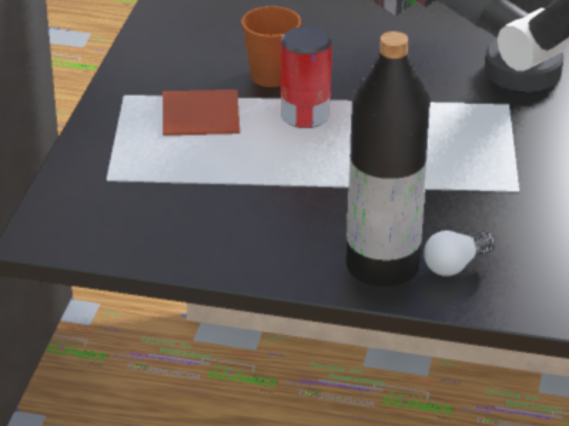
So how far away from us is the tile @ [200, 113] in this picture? About 2.3 metres from the camera.
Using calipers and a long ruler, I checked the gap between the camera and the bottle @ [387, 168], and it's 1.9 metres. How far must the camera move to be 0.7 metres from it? That would be 1.2 metres.
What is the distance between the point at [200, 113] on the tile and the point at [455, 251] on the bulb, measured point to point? 0.5 metres
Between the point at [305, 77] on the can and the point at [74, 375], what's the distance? I get 1.1 metres.
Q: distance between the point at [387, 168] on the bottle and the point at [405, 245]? It comes to 0.1 metres.
